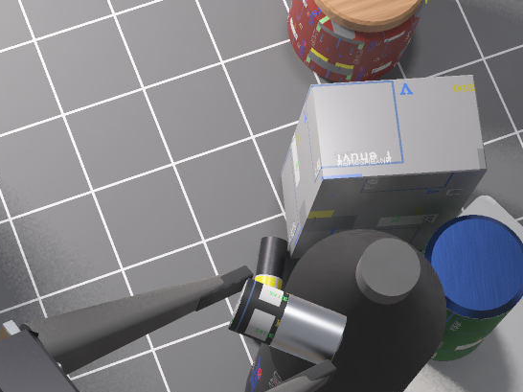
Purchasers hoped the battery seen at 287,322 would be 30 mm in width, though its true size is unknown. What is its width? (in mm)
25
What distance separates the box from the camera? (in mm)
1072
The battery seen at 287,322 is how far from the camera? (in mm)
835
